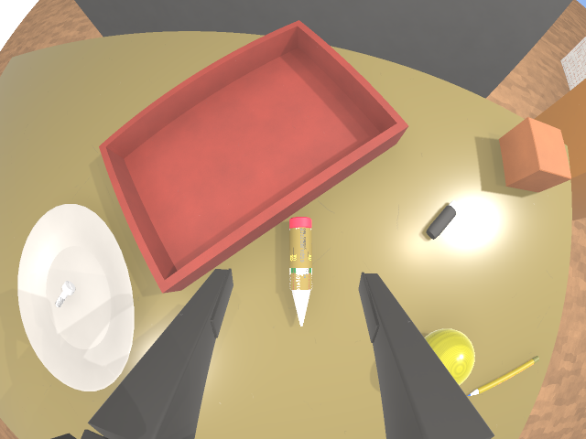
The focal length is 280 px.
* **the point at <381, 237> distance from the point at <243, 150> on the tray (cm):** 15
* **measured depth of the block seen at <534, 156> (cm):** 19
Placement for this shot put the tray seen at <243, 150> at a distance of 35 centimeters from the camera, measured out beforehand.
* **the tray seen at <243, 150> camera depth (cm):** 35
